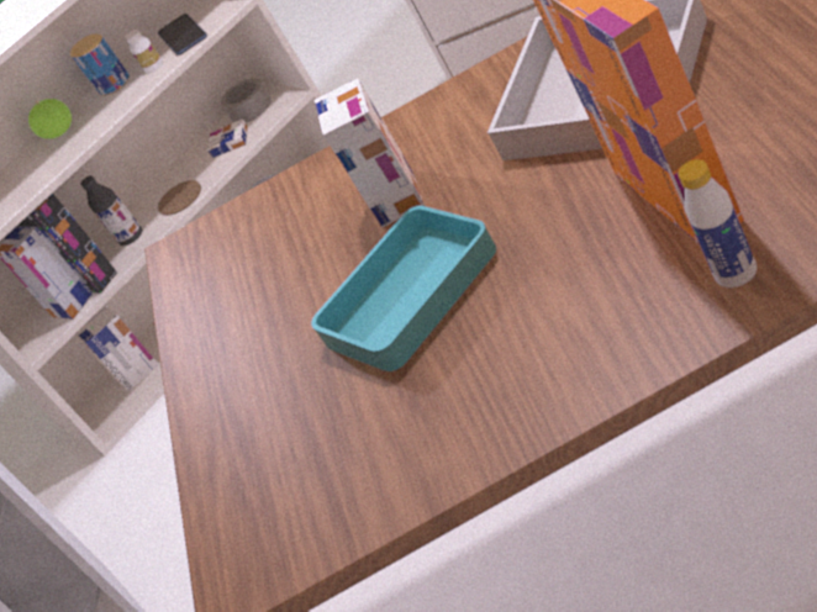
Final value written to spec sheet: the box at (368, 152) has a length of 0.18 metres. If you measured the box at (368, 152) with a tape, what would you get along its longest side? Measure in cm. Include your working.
Actual size ≈ 18.0 cm (given)
Answer: 18.0 cm
